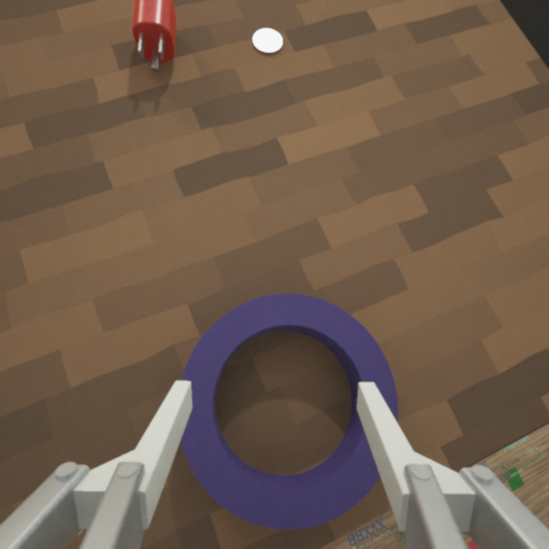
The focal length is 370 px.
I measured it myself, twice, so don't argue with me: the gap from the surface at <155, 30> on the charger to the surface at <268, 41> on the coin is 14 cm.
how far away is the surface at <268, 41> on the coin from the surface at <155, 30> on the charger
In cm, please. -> 14 cm
